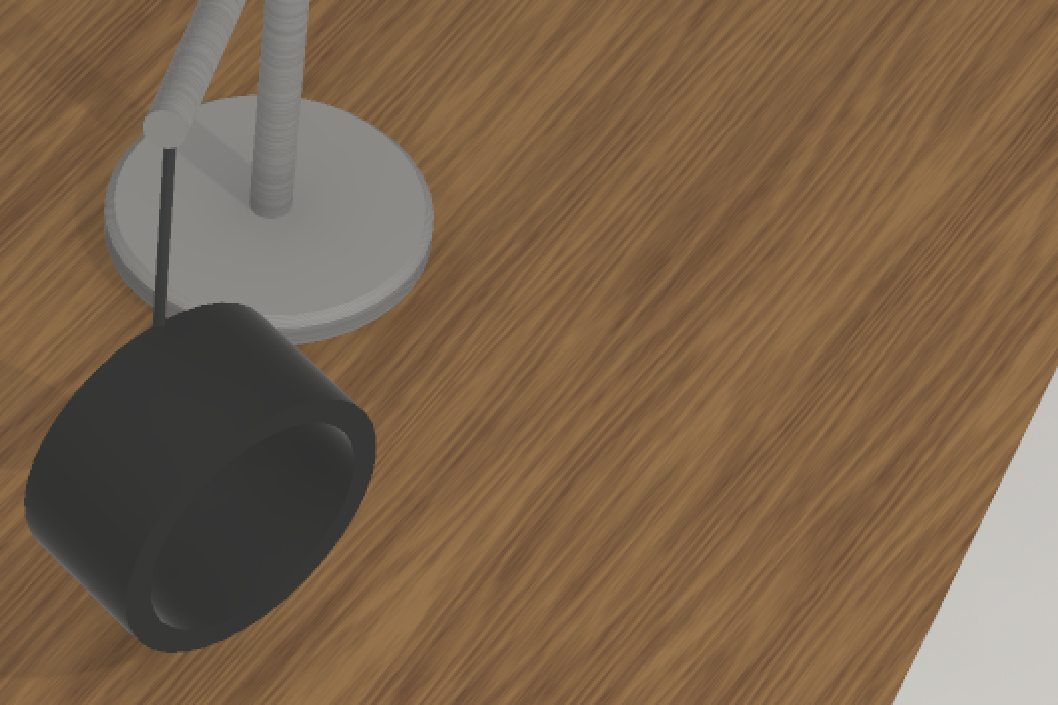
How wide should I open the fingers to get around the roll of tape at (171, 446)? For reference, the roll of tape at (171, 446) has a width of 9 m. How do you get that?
9 m can't be right, so I'll go by the picture.
Distance from the camera ≈ 165.2 cm
Edges: (87, 589), (313, 363)
Apparent span = √((313 - 87)² + (589 - 363)²) = 320 px
Focal length ≈ 5650 px
Real span = distance from the camera · apparent span / focal length = 165.2 · 320 / 5650 = 9.4 cm
